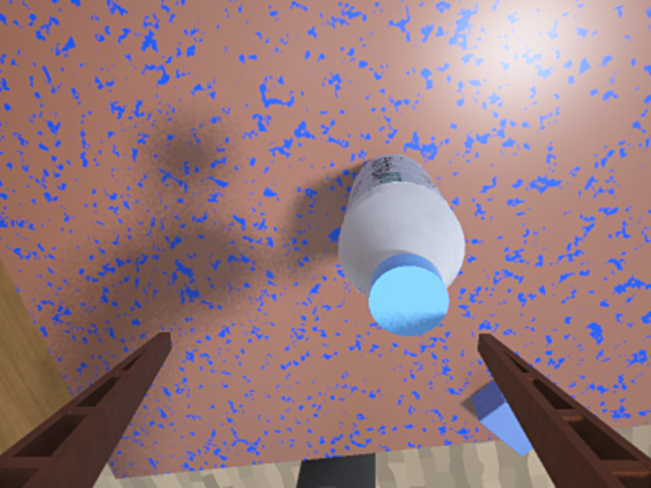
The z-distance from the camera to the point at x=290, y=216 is 35.2 centimetres.
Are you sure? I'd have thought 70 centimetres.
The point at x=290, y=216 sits 35.2 centimetres from the camera.
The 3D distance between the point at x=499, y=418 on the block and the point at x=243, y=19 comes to 37.9 centimetres.
